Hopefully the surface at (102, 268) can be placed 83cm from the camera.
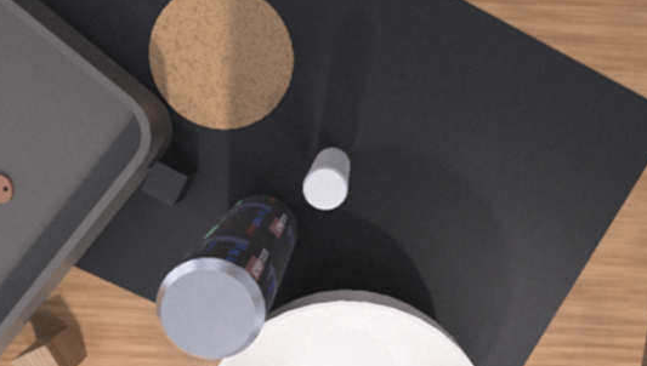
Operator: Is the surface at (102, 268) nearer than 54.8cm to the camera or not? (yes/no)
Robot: Yes
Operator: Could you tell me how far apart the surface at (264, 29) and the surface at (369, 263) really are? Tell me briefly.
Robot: approx 18.7cm
